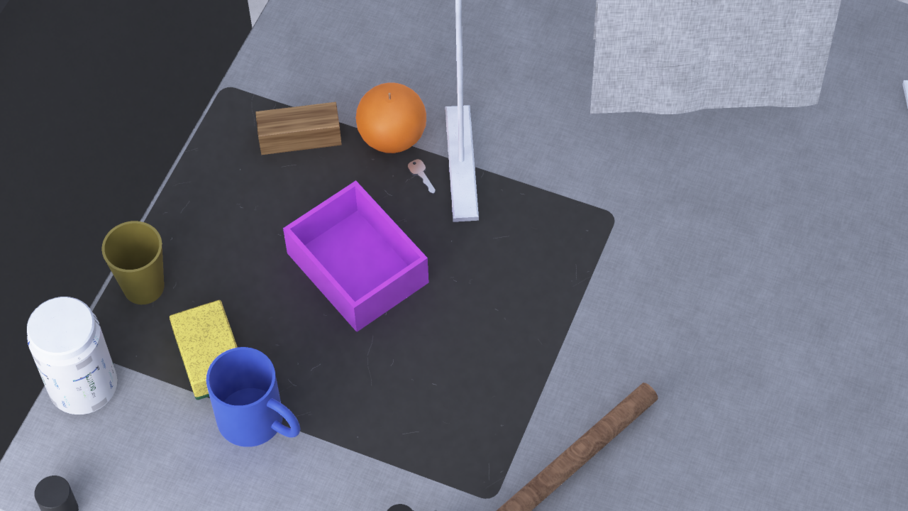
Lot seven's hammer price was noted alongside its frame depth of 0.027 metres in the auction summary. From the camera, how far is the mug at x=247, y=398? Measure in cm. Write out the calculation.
Actual span ≈ 11.2 cm
Opposite edges: (225, 351), (265, 442)
Span in the image = sqrt((265 - 225)^2 + (442 - 351)^2) = 99 px
Focal length ≈ 1960 px
Distance from the camera = focal length * actual span / span in the image = 1960 * 11.2 / 99 = 221.7 cm
